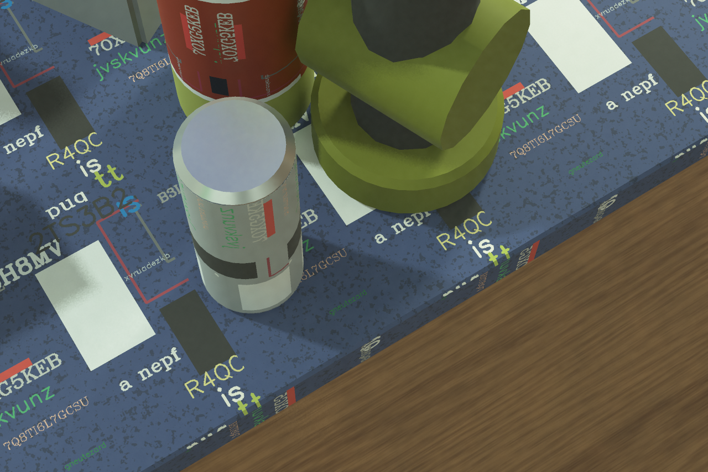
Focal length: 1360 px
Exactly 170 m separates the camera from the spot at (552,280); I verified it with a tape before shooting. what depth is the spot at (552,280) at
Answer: About 172.6 cm, going by the photo. Is 170 m a typo?
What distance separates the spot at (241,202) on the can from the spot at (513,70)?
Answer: 23.9 cm.
